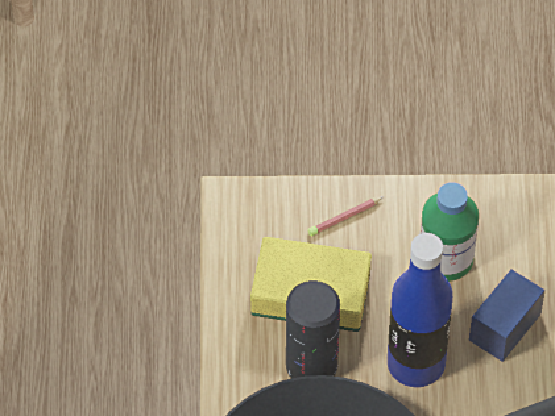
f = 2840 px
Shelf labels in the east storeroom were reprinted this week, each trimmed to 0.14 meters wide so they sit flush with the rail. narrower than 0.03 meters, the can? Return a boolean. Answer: false
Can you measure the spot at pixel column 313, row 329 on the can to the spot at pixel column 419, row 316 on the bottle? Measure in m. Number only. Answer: 0.1
